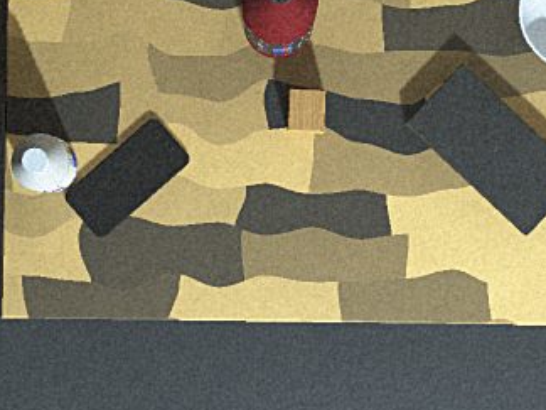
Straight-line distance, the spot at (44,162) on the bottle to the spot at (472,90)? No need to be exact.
0.5 m

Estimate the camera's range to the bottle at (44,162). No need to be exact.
1.9 m

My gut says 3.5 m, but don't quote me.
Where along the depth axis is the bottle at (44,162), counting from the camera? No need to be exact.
1.9 m

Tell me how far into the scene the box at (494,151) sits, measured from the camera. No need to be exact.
2.1 m

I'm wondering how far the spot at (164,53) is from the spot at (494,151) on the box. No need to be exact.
0.4 m

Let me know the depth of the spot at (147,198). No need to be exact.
2.1 m

